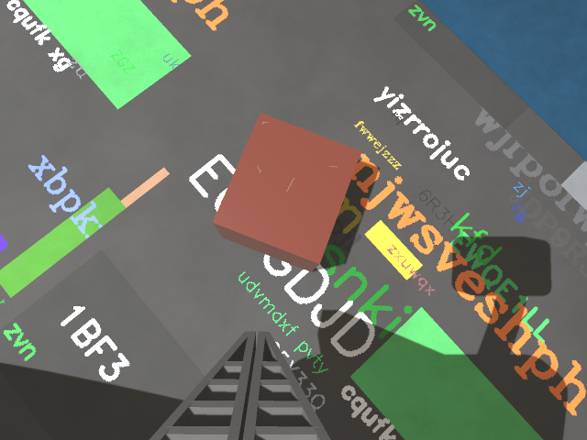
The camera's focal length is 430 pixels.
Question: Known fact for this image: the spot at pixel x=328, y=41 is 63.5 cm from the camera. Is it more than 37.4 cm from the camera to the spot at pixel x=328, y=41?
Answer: yes

